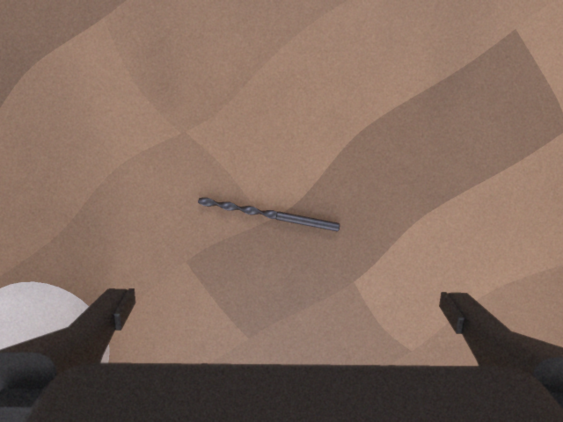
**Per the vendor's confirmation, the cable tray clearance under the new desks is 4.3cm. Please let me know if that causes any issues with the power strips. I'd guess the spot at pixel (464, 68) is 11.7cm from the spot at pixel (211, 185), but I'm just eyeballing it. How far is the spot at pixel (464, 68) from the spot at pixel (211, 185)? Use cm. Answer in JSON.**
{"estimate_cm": 10.8}

